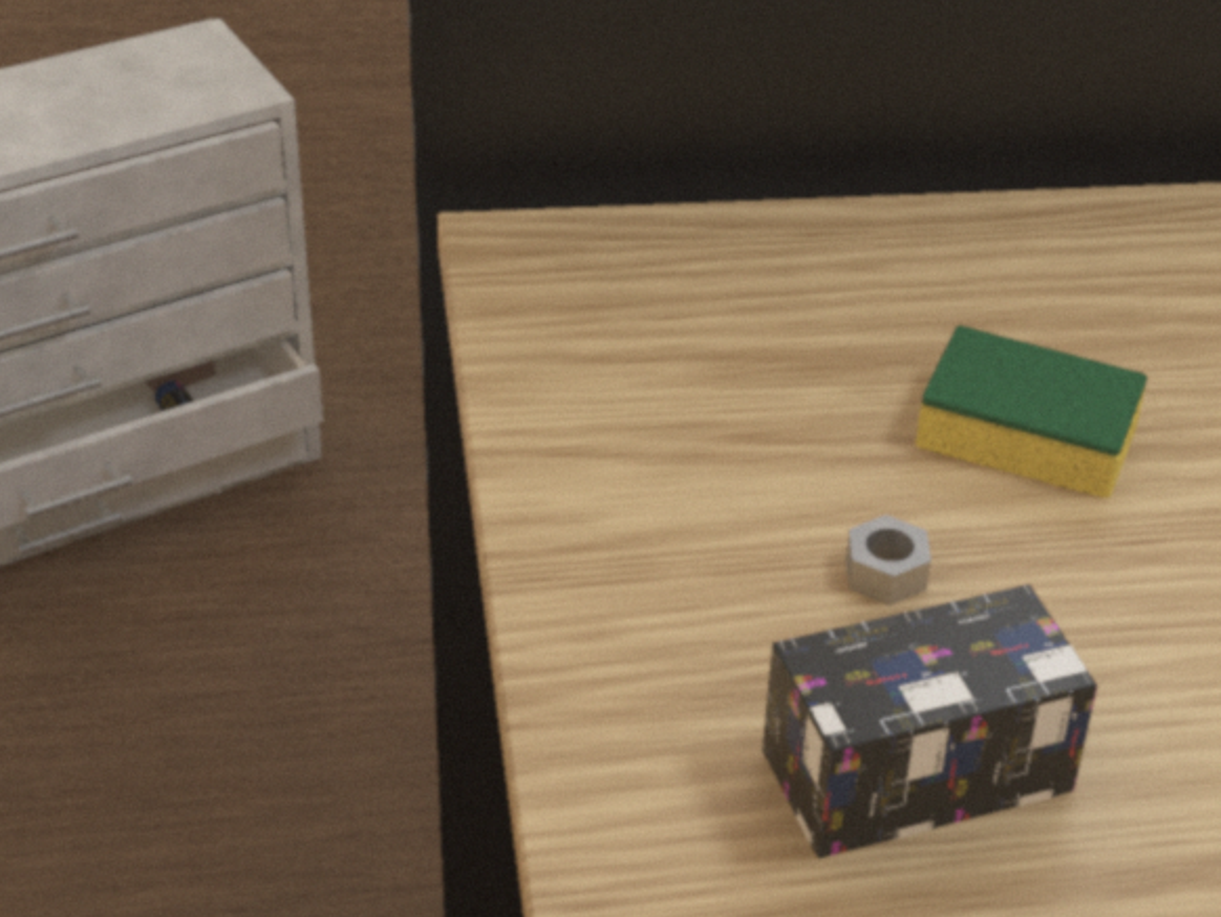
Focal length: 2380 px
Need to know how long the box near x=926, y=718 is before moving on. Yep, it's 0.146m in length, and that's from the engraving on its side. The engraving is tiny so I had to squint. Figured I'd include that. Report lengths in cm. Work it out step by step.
True span ≈ 14.6 cm (given)
So the length is 14.6 cm.
